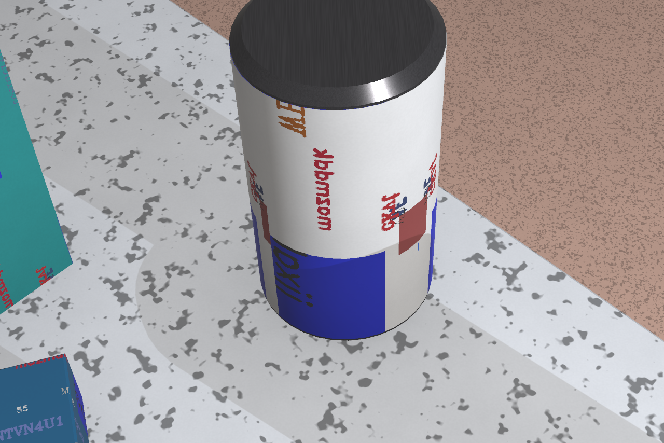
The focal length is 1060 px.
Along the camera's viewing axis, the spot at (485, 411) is 0.37 metres out.
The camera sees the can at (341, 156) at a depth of 0.31 metres.
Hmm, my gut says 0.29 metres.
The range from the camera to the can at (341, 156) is 0.31 metres.
